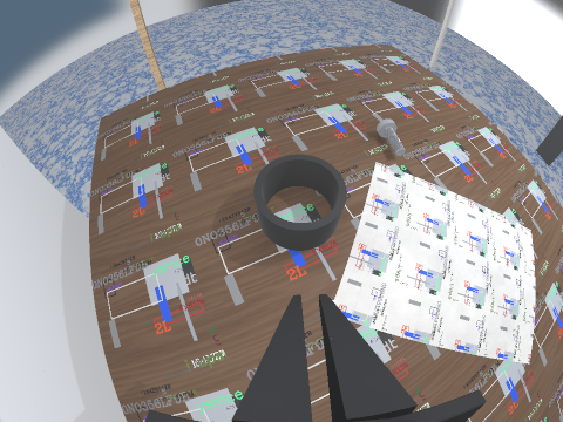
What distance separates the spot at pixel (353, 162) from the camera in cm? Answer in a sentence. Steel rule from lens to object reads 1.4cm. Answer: Roughly 31.8cm. The 1.4cm figure must have the wrong number or unit.
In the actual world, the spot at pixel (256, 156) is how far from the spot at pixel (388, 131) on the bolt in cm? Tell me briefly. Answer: Around 19.3cm.
